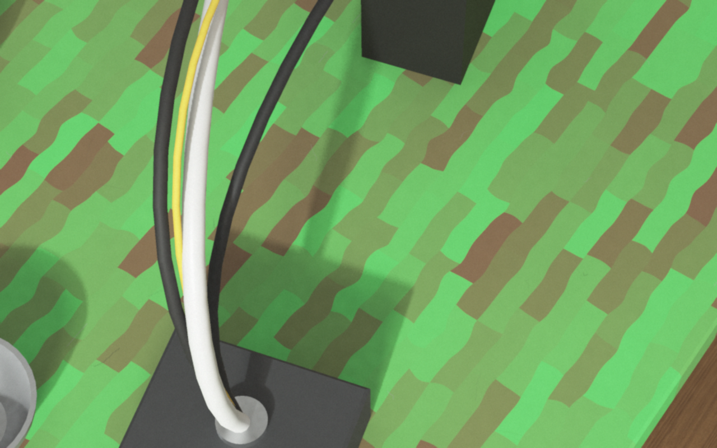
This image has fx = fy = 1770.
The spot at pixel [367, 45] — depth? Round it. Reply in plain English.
Relative to the camera, the spot at pixel [367, 45] sits at a depth of 42 inches.

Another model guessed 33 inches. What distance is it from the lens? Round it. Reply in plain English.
The camera sees the spot at pixel [367, 45] at a depth of 42 inches.

